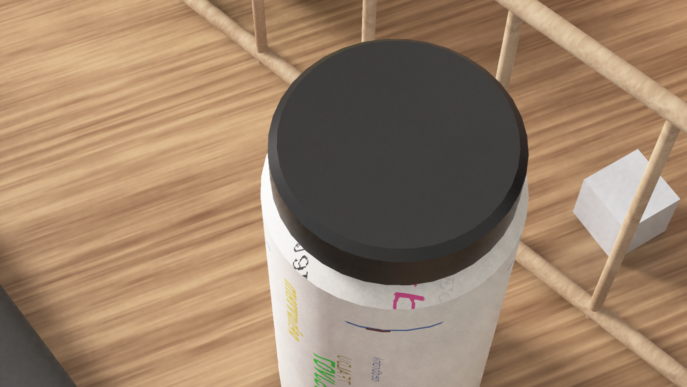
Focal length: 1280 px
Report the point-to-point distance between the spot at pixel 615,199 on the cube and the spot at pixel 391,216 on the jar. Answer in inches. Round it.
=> 6
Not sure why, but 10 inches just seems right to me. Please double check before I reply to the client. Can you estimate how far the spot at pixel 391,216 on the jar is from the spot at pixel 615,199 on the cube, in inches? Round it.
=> 6
